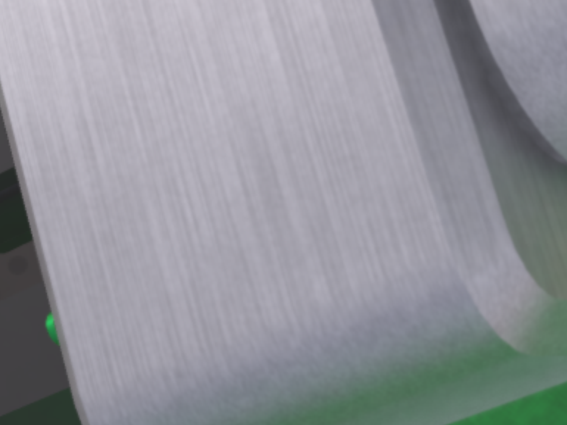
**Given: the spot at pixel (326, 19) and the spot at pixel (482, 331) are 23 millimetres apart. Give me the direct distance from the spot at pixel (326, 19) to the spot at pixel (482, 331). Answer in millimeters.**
23

